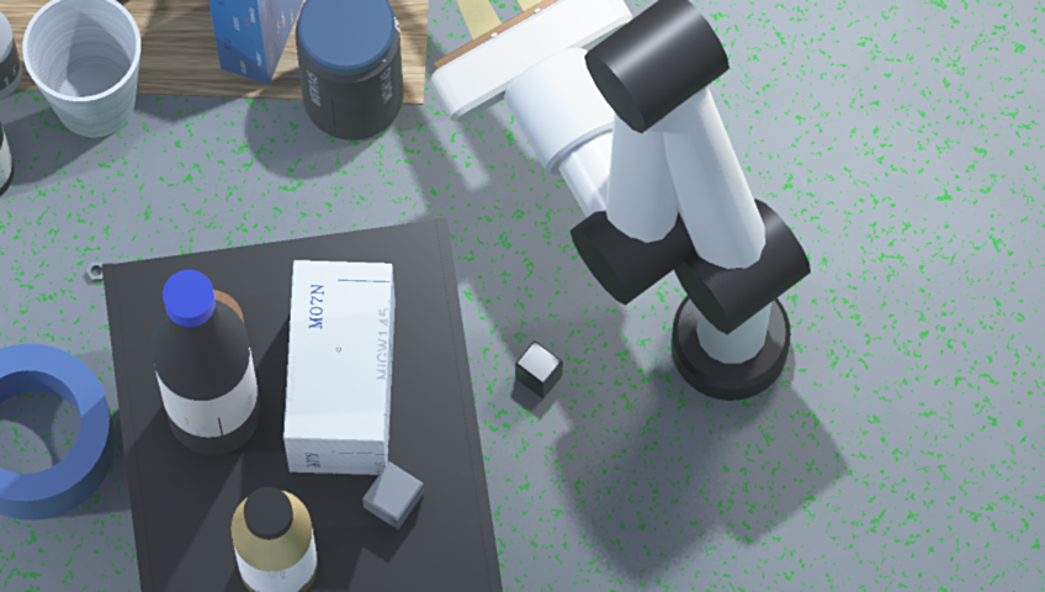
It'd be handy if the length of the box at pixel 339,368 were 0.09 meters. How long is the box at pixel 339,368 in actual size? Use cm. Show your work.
Depth ~ 271.6 cm
Edges: (334, 472), (344, 263)
Size in the image = sqrt((344 - 334)**2 + (472 - 263)**2) = 209 px
Focal length ~ 4260 px
True size = depth * size in the image / focal length = 271.6 * 209 / 4260 = 13.3 cm
